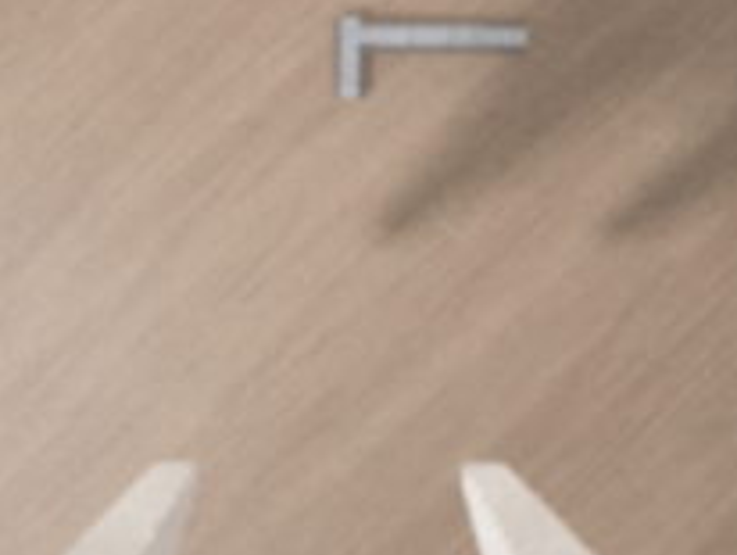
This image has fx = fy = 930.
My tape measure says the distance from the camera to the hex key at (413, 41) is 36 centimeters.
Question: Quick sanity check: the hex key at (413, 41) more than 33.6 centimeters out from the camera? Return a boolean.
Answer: True

